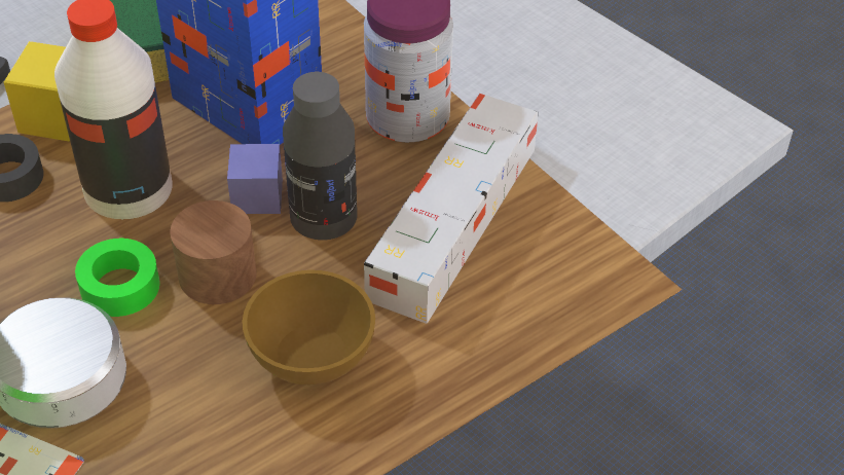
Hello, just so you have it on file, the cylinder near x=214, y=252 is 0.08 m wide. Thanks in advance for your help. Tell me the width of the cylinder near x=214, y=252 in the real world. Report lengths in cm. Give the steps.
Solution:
Real size = 8.0 cm (your figure)
So the width is 8.0 cm.
